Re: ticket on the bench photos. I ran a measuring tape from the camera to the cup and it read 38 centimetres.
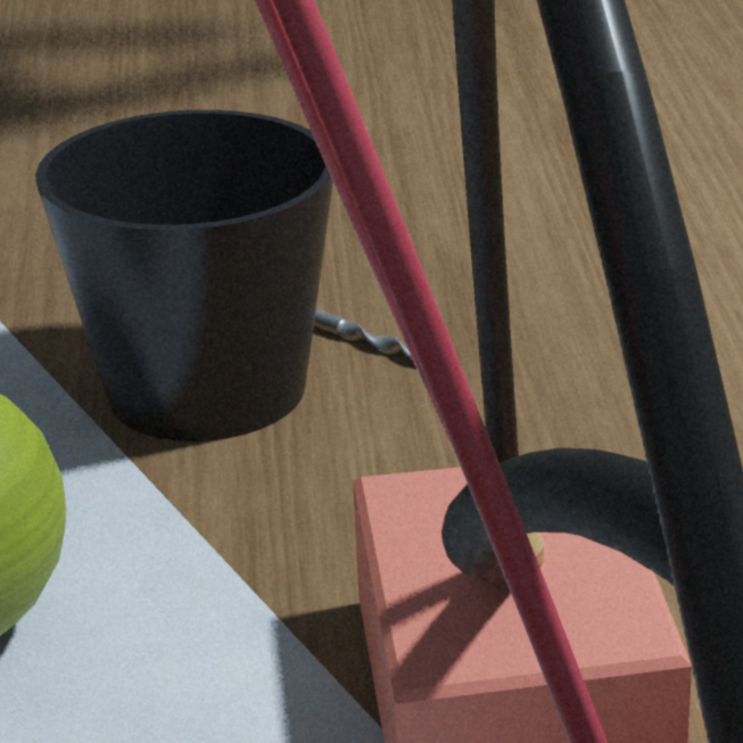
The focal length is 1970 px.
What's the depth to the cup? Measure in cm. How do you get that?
Distance = 38.0 cm (your figure)
There's nothing to calculate: the depth is 38.0 cm.
